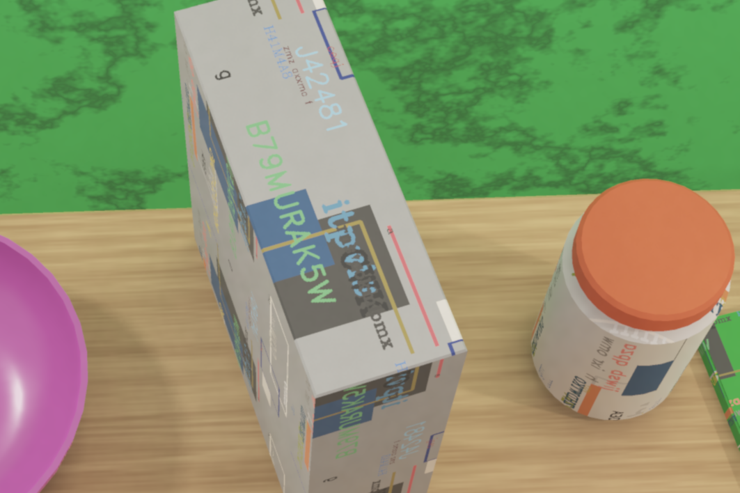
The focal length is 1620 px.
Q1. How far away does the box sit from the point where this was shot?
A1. approx. 592mm

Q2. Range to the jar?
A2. approx. 677mm

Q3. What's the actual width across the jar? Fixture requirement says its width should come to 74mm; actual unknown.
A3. approx. 71mm

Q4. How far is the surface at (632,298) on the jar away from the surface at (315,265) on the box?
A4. approx. 159mm

